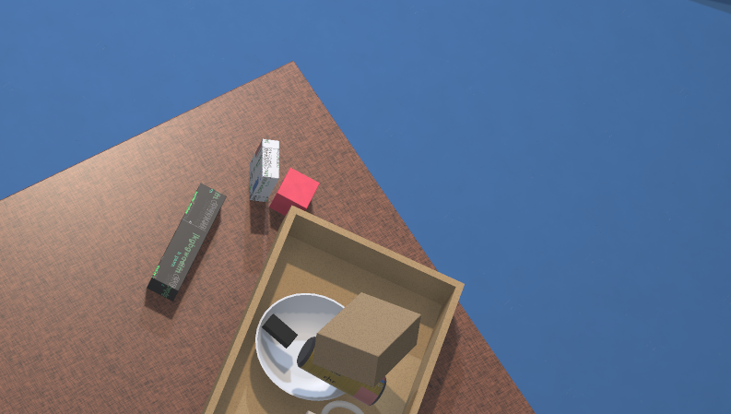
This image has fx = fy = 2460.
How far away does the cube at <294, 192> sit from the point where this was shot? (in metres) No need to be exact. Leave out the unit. 3.9
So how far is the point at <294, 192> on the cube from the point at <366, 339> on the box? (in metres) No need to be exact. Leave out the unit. 0.3
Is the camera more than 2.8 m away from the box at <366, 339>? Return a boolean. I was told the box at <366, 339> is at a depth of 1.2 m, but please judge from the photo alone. true
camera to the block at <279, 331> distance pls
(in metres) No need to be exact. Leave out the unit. 3.8
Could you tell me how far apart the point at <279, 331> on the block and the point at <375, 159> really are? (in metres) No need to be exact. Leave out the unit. 1.4
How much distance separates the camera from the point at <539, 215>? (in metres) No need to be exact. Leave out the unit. 5.2
